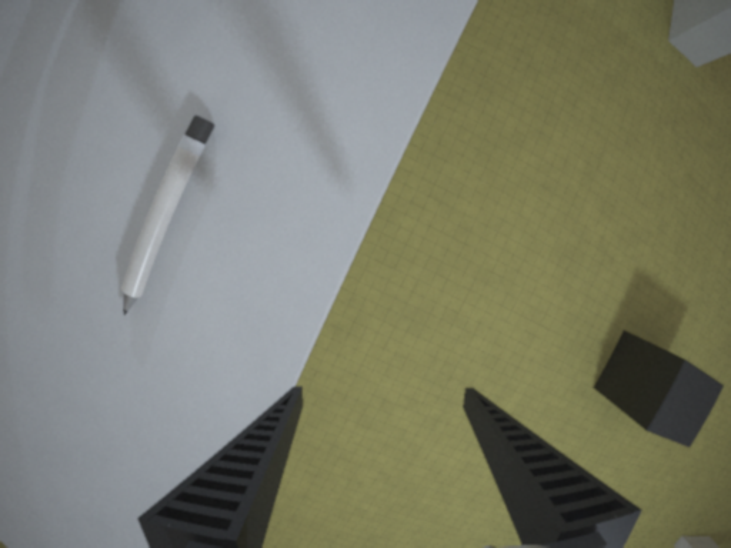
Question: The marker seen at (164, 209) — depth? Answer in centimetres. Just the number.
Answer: 21.8

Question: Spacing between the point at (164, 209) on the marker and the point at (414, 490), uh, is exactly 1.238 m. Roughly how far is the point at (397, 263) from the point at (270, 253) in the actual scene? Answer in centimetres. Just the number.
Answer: 81

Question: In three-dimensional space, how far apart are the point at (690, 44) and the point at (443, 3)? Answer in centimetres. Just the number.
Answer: 144.6

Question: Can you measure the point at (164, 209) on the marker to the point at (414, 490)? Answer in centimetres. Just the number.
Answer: 123.8

